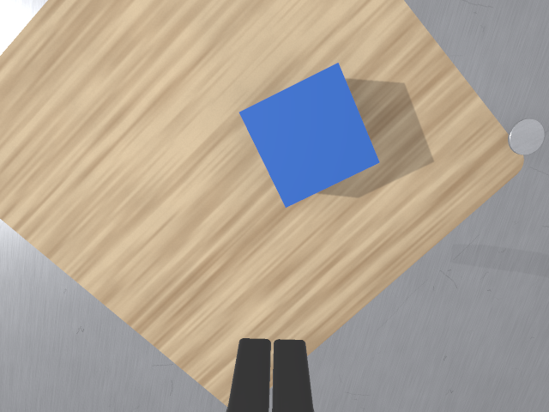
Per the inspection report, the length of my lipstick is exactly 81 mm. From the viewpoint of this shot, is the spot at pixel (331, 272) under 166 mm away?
No.
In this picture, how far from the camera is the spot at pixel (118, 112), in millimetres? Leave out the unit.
216
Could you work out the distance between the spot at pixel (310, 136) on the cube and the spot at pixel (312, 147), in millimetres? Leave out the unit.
5
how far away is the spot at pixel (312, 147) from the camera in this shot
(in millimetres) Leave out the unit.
175
